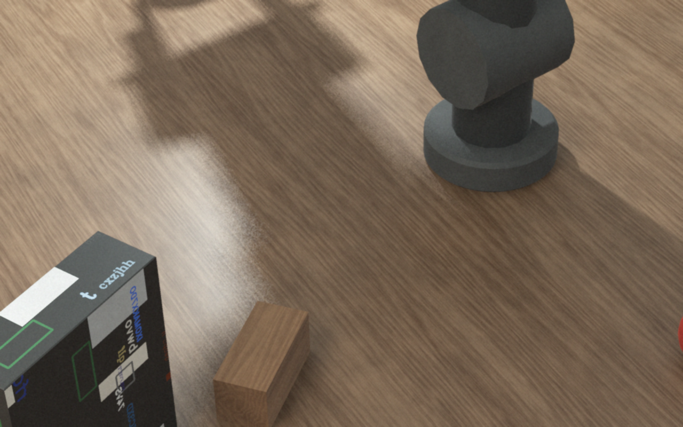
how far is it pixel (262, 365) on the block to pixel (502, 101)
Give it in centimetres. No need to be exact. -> roughly 37 cm
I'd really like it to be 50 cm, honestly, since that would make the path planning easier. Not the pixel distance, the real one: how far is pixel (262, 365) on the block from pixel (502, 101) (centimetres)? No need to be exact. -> roughly 37 cm
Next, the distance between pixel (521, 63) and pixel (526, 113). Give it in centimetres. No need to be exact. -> roughly 8 cm
